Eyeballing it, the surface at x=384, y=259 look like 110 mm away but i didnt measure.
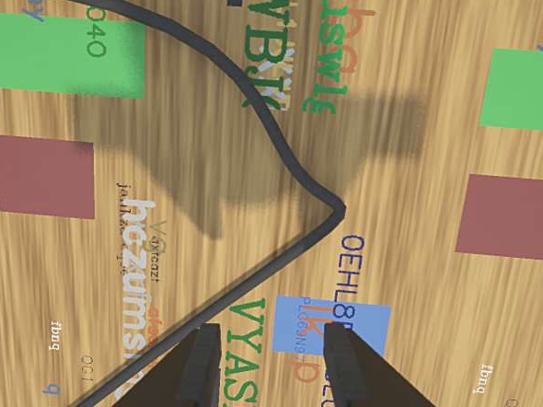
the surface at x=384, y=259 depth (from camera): 137 mm.
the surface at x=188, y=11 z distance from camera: 122 mm.
